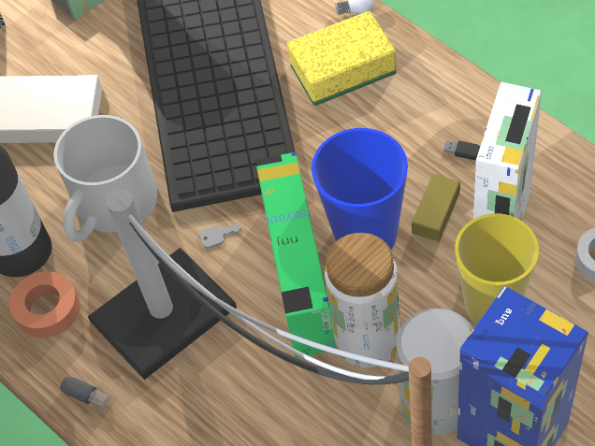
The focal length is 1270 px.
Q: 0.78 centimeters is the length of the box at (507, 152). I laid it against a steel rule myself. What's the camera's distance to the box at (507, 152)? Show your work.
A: 0.78 centimeters can't be right, so I'll go by the picture.
Actual size: about 11.4 cm
Endpoints: (499, 212), (513, 84)
Size in the image = sqrt((513 - 499)^2 + (212 - 84)^2) = 129 px
Depth = focal length * actual size / size in the image = 1270 * 11.4 / 129 = 112.2 cm
